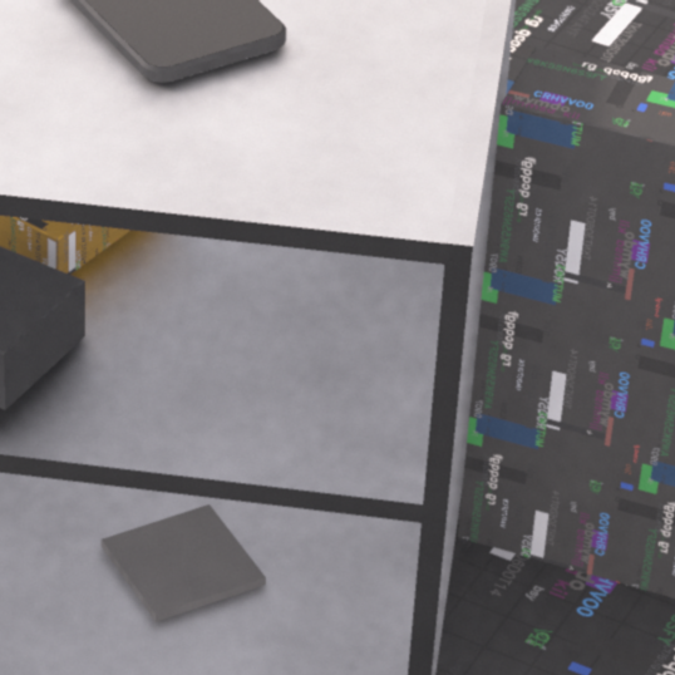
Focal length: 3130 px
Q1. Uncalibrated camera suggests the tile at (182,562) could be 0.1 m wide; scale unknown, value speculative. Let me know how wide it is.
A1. 0.06 m

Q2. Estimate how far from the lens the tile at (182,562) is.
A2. 1.6 m

